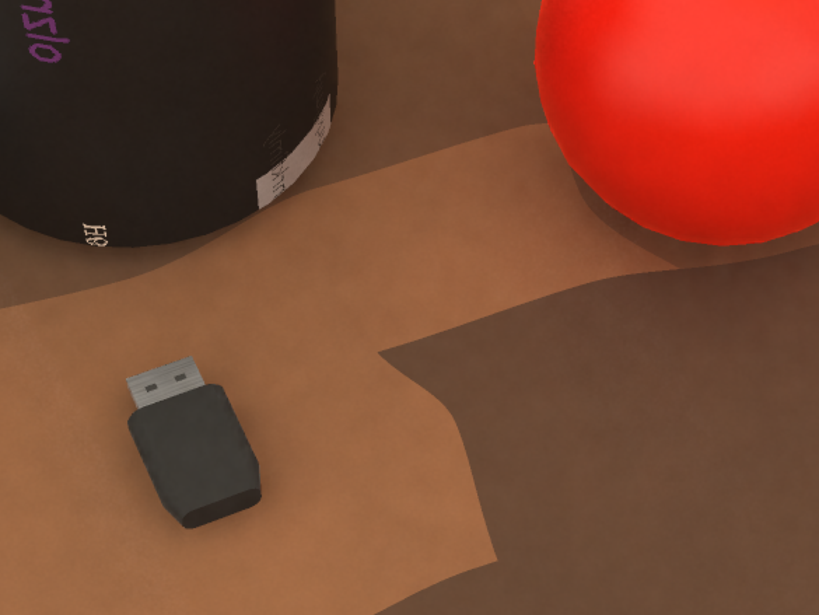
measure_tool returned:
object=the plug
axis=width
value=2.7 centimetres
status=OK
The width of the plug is 2.7 centimetres.
